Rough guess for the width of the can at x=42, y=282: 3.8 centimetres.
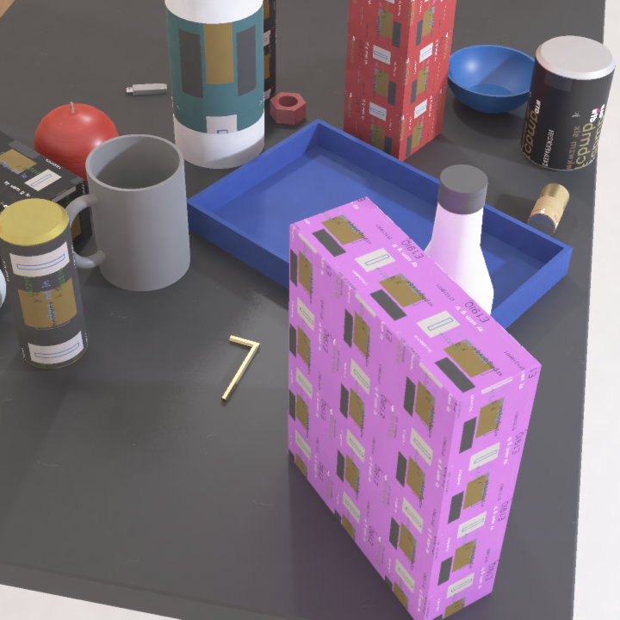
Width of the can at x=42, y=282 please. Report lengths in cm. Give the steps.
Depth ≈ 86.8 cm
Edge pixels: (7, 290), (77, 276)
Size in pixels = √((77 − 7)² + (290 − 276)²) = 71 px
Focal length ≈ 1160 px
True size = depth × size in pixels ÷ focal length = 86.8 × 71 ÷ 1160 = 5.3 cm
